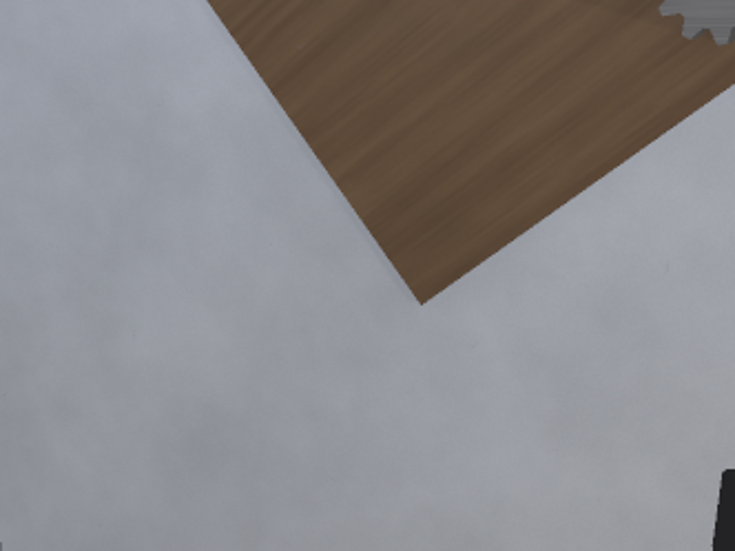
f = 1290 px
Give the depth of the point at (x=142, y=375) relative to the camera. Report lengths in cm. 52.2
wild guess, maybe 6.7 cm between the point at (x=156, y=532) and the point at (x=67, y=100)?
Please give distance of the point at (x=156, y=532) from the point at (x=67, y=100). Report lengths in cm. 18.1
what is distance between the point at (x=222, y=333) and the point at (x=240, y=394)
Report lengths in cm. 2.5
